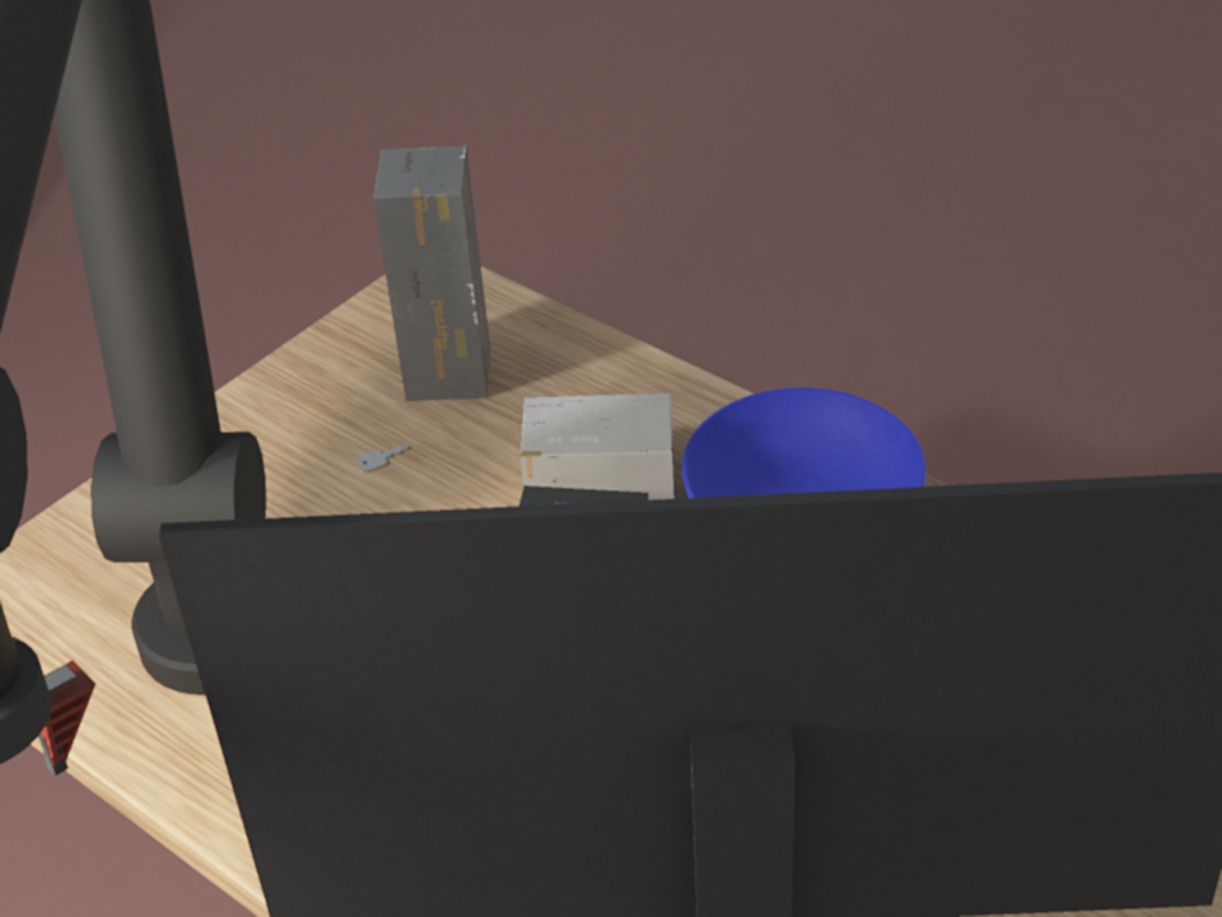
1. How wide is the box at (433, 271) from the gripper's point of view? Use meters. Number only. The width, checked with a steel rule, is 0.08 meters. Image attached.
0.08
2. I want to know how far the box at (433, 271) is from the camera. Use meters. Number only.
1.62
